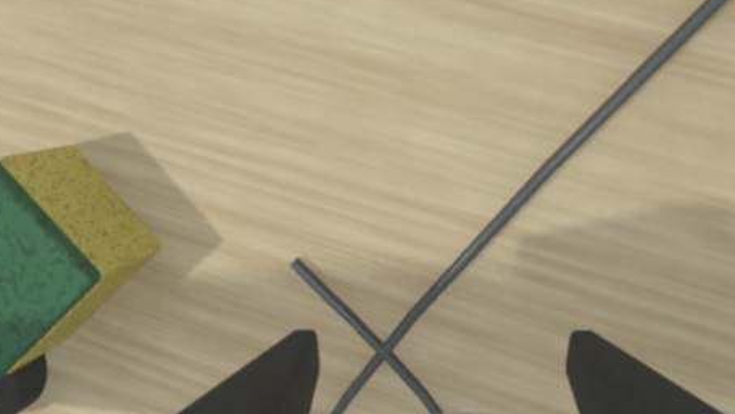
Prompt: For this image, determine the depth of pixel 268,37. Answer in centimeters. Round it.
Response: 19 cm

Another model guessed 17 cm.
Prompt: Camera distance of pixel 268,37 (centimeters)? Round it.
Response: 19 cm

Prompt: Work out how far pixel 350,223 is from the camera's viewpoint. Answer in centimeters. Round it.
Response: 20 cm

